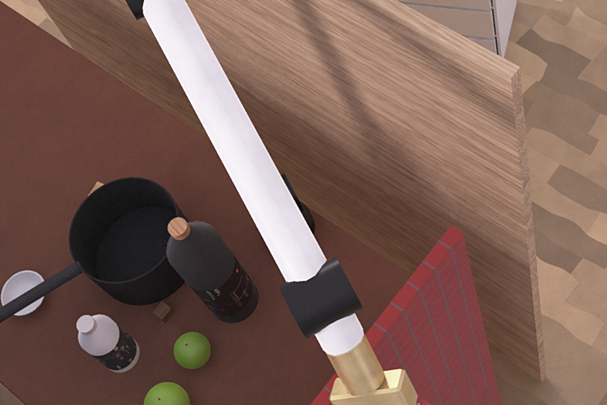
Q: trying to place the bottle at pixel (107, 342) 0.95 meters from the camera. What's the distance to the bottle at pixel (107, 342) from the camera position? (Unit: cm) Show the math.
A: Real span ≈ 6.3 cm
Edge pixels: (93, 356), (119, 327)
Span in the image = √((119 - 93)² + (356 - 327)²) = 39 px
Focal length ≈ 1100 px
Distance from the camera = focal length · real span / span in the image = 1100 · 6.3 / 39 = 177.7 cm
